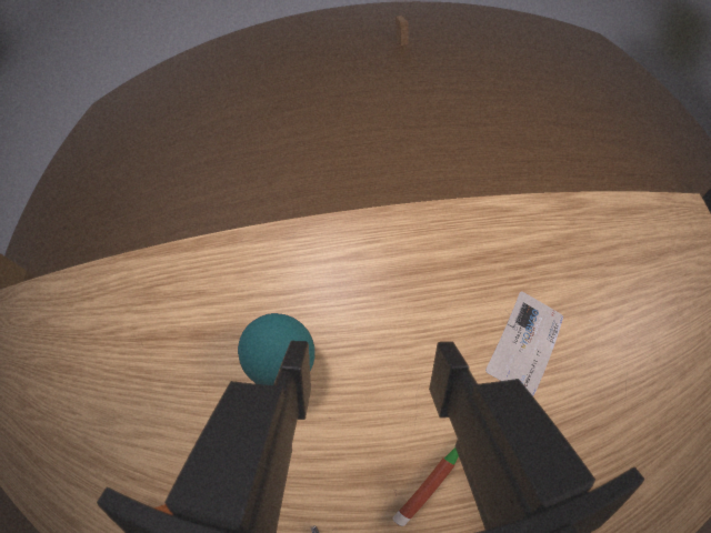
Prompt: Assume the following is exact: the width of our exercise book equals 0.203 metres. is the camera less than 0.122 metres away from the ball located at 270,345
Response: no

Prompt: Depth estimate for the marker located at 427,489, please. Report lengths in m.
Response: 0.172

